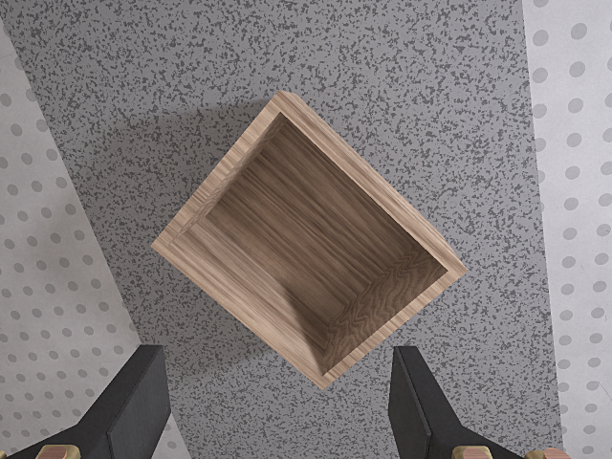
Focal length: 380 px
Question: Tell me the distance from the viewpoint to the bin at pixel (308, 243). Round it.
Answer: Approx. 25cm

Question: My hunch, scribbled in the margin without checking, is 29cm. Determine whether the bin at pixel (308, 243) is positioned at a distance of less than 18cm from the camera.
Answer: No

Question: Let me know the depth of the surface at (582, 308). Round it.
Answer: Approx. 25cm

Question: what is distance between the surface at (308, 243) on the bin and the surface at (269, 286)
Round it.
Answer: Approx. 4cm

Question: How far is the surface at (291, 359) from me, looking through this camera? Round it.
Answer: Approx. 21cm

